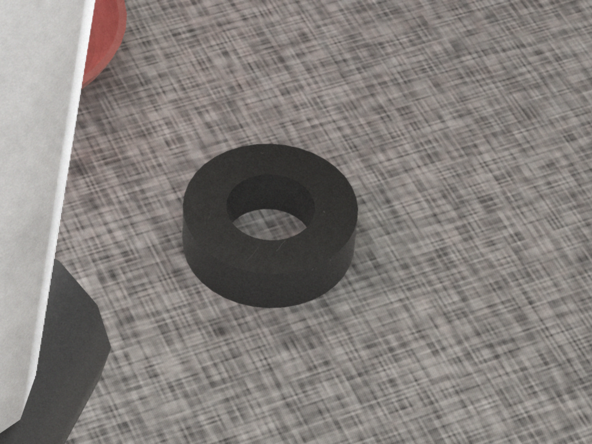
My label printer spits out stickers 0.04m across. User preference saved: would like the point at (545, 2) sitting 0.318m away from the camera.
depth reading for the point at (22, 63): 0.393m
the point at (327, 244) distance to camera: 0.699m
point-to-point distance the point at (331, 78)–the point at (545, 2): 0.103m
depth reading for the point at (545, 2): 0.819m
